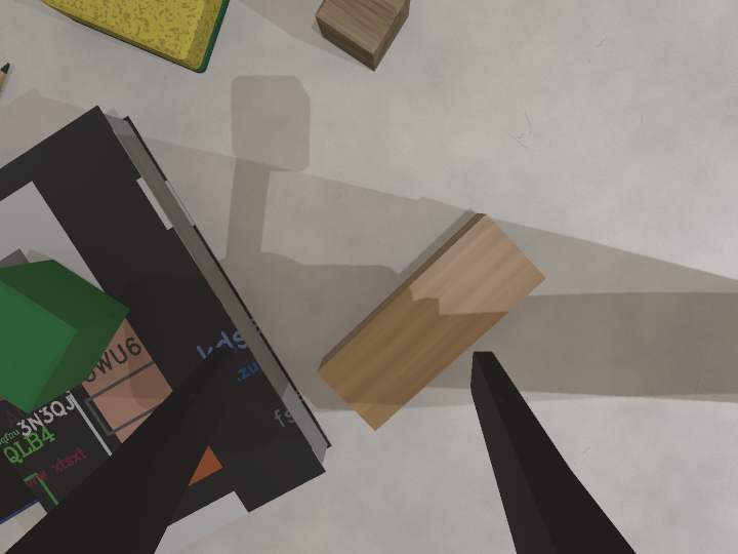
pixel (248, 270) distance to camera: 0.25 metres
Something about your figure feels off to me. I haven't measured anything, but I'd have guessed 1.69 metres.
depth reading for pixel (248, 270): 0.25 metres
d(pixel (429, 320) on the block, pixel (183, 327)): 0.11 metres
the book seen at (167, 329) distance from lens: 0.22 metres
